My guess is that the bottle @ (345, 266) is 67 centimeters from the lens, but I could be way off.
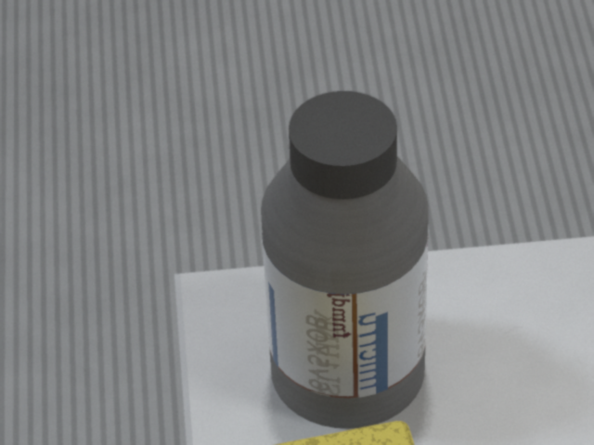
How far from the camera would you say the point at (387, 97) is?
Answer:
180 centimeters
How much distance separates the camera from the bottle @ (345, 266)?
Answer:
58 centimeters
